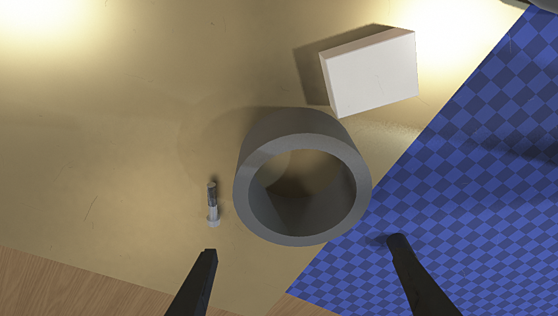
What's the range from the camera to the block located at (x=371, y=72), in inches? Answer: roughly 7 in
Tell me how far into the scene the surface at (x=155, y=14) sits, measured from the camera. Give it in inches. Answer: roughly 7.2 in
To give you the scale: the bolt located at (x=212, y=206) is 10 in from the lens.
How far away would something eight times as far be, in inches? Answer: 80 in
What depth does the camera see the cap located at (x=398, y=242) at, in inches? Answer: roughly 11 in
